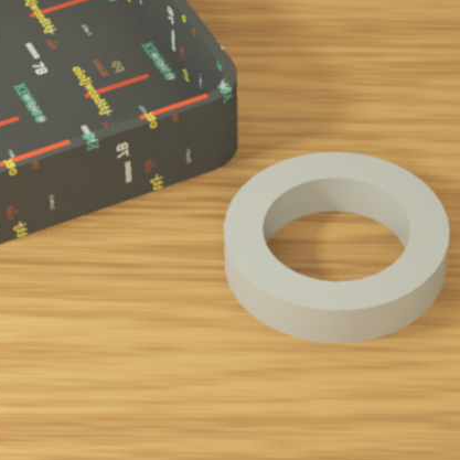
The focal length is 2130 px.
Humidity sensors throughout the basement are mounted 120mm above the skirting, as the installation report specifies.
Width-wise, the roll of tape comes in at 113mm.
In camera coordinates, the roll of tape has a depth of 1059mm.
